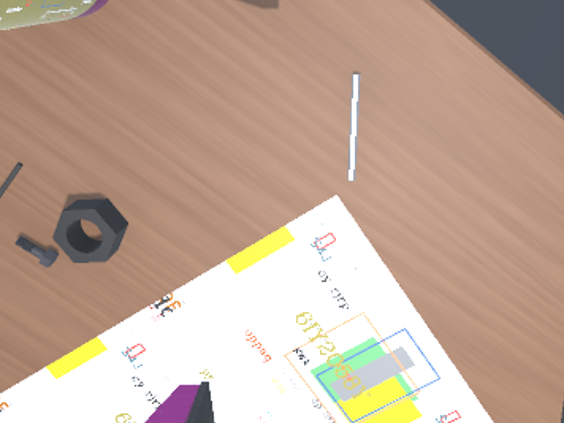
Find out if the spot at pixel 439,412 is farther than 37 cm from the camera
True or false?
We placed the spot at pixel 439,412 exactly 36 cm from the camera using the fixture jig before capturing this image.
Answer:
false
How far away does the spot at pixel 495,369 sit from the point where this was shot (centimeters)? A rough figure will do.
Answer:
34
